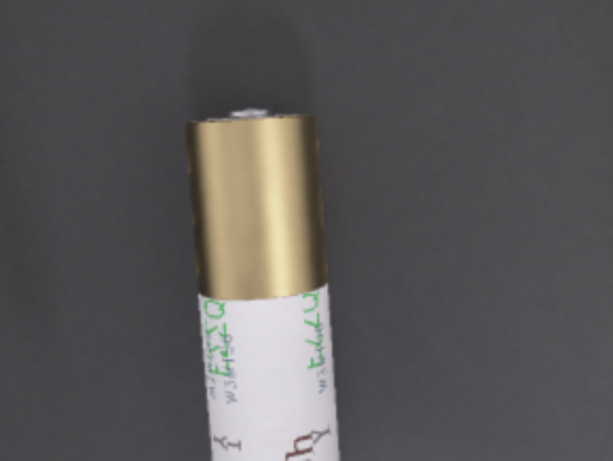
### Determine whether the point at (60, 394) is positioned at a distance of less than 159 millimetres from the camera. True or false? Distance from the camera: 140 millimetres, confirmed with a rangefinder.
True

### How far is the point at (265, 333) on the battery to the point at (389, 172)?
About 31 millimetres

